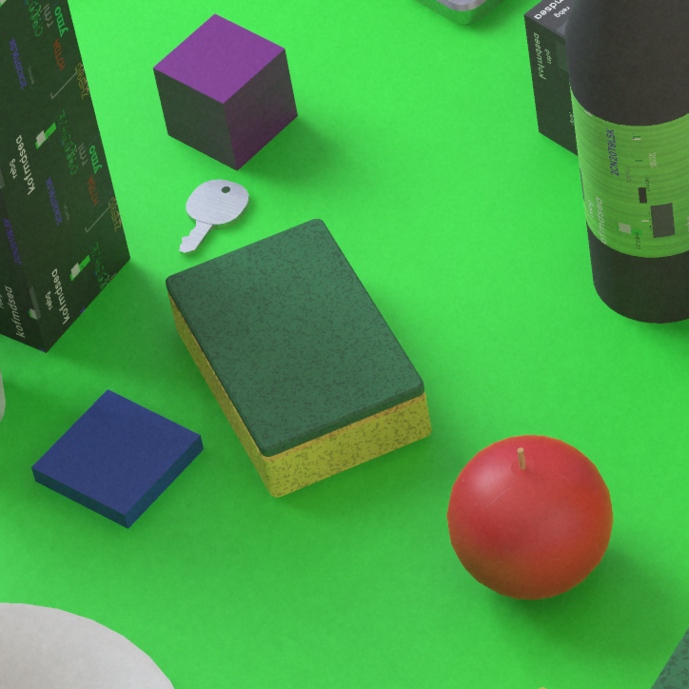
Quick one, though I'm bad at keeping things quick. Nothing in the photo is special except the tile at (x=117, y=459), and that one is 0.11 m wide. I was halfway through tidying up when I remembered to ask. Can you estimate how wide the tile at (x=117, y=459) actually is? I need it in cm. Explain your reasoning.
Physical span ≈ 11.0 cm (your figure)
No estimate is needed, so the answer is 11.0 cm.
